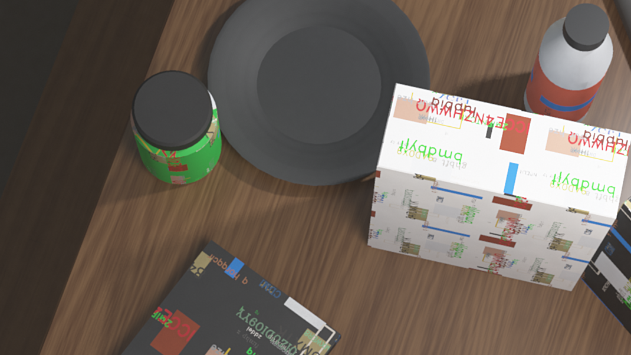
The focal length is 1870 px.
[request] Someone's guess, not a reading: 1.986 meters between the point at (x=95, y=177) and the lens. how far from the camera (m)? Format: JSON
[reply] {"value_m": 2.035}
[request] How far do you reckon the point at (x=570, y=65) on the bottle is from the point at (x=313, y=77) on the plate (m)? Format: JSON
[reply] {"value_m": 0.218}
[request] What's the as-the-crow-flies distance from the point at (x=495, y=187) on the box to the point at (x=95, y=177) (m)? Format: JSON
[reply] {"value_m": 0.933}
